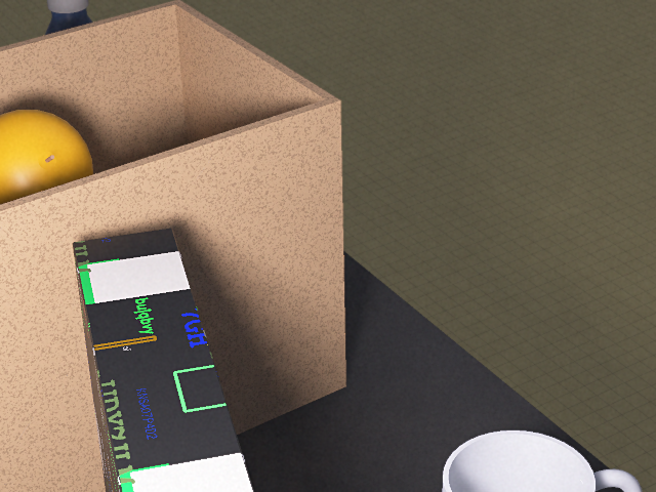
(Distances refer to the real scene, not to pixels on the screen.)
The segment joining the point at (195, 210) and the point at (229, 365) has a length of 4.8 inches.
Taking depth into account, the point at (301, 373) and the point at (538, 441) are 8.1 inches apart.
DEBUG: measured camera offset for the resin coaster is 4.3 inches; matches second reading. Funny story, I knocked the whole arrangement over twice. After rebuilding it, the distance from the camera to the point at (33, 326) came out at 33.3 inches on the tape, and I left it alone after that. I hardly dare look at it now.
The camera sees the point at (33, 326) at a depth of 33.3 inches.
